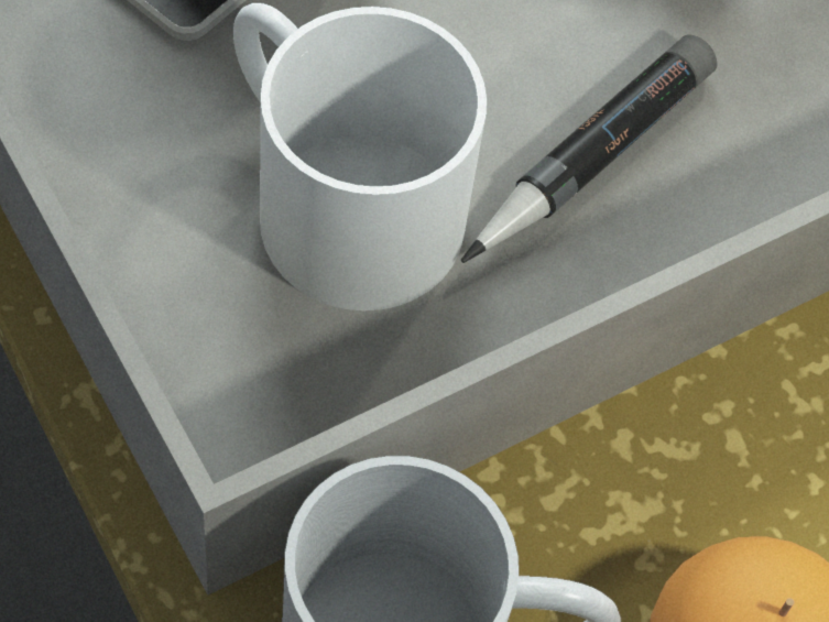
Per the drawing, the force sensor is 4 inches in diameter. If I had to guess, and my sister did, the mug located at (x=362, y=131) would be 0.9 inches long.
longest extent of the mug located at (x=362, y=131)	4.5 inches
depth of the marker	30.9 inches
